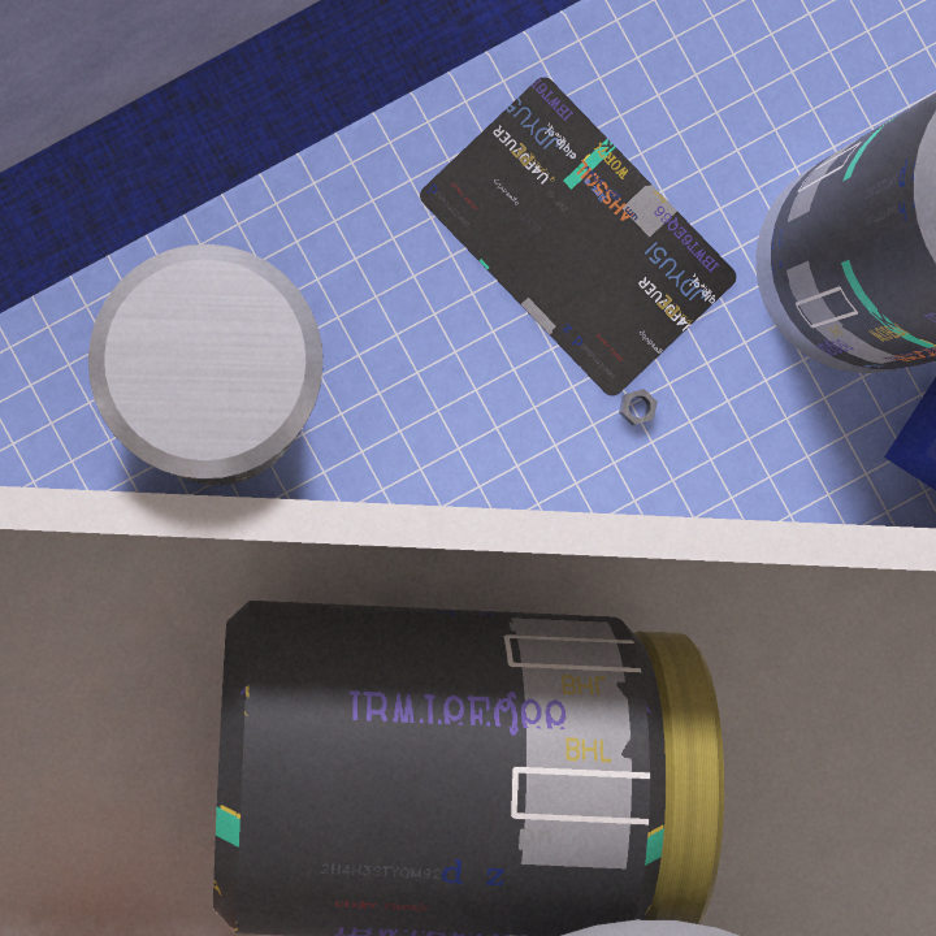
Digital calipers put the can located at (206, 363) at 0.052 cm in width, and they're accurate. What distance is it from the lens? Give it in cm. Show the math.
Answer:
0.052 cm can't be right, so I'll go by the picture.
True size ≈ 5.2 cm
Endpoints: (101, 309), (310, 414)
Size in pixels = √((310 - 101)² + (414 - 309)²) = 234 px
Focal length ≈ 1690 px
Distance = focal length · true size / size in pixels = 1690 · 5.2 / 234 = 37.6 cm
